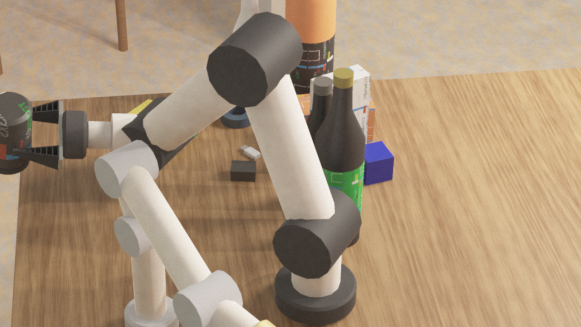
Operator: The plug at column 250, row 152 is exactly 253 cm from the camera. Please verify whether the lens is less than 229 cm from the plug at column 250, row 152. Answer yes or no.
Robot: no
